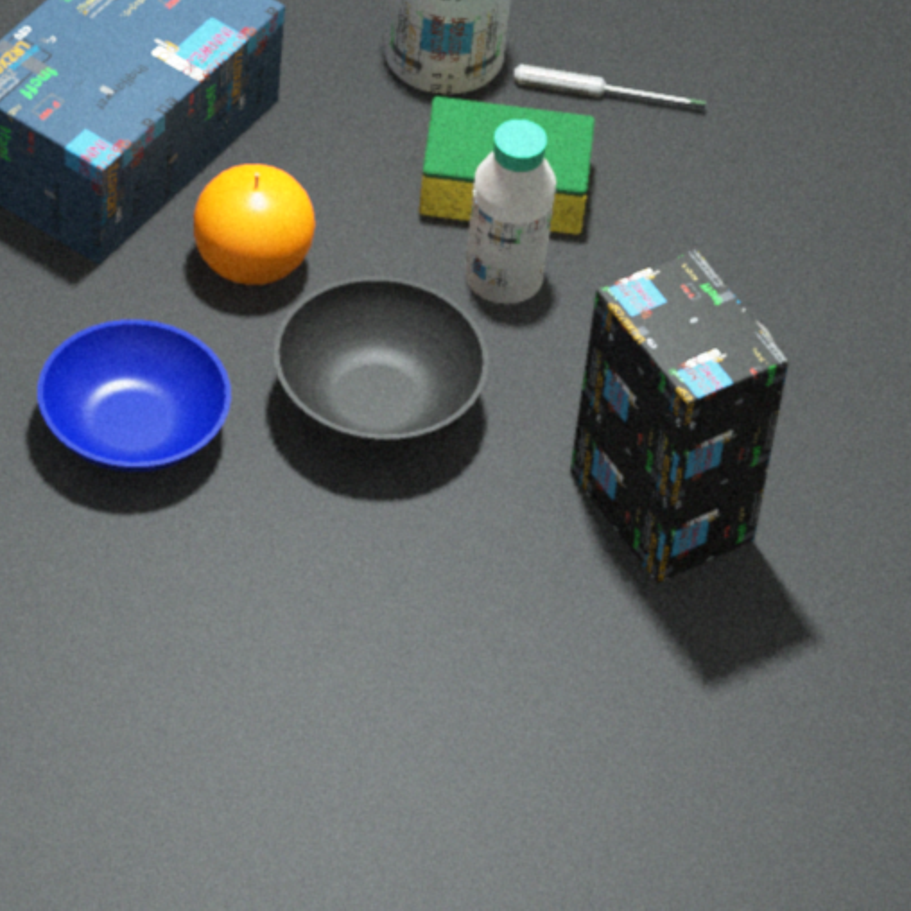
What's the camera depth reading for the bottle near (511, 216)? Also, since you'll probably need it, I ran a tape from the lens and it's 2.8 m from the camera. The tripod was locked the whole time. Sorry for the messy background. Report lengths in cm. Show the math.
Depth = 280.0 cm (as stated)
Answer: 280.0 cm
